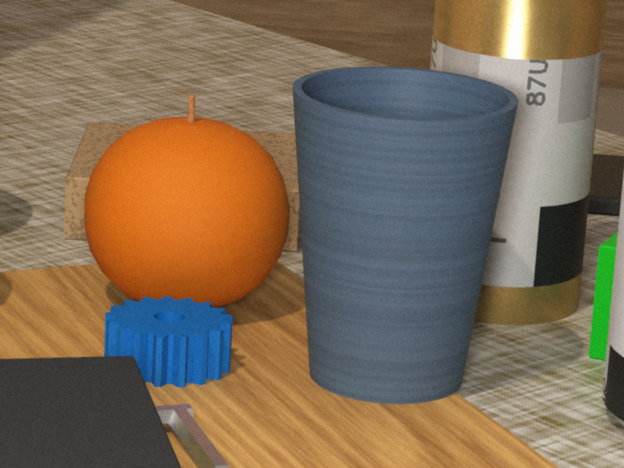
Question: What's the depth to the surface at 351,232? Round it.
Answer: 78cm

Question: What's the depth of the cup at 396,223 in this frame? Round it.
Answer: 77cm

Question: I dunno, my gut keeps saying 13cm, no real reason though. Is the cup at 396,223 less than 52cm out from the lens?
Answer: No

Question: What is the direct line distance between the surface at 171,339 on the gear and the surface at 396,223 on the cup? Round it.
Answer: 9cm

